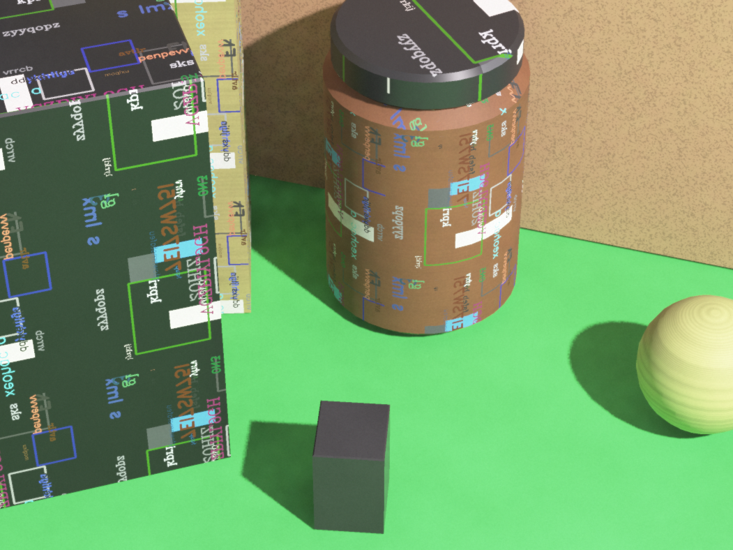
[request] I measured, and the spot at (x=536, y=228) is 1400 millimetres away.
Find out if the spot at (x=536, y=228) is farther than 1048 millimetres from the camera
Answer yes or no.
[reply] yes
